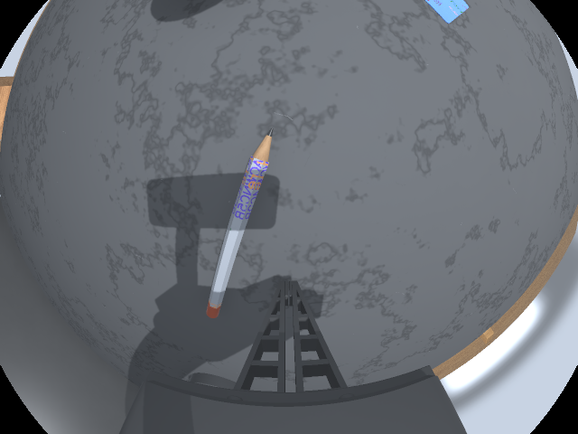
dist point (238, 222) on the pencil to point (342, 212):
60 millimeters
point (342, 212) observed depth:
117 millimeters
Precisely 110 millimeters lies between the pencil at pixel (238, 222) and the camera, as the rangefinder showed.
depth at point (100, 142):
101 millimeters
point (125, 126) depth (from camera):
98 millimeters
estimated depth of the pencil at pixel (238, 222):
110 millimeters
